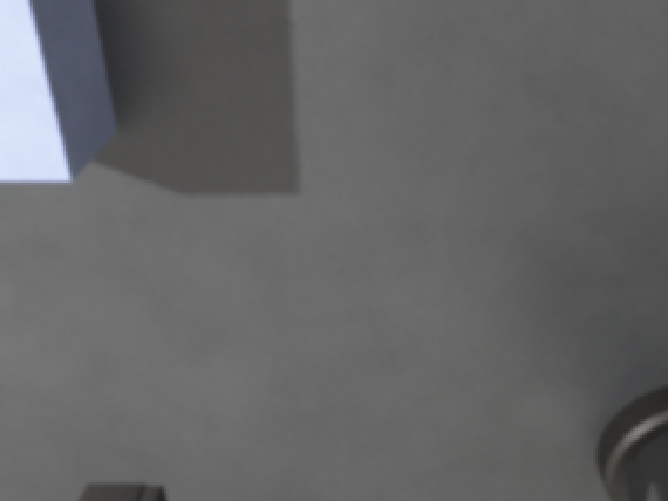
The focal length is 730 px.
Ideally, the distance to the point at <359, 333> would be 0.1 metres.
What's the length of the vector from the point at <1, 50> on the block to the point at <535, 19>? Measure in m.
0.187
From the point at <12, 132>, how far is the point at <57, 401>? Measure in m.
0.175
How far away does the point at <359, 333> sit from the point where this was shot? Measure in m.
0.352
